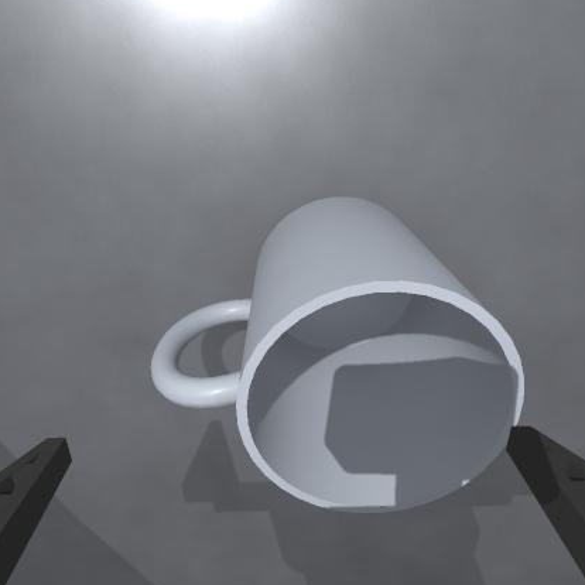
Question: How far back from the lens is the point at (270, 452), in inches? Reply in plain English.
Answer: Roughly 5.4 inches from the viewpoint.

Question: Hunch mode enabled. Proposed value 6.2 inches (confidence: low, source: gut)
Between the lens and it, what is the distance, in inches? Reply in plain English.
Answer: 5.4 inches, roughly.

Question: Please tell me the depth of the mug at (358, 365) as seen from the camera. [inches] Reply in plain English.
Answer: That's 8.4 inches.

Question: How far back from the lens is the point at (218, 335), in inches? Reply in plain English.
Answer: About 9.1 inches from the camera.

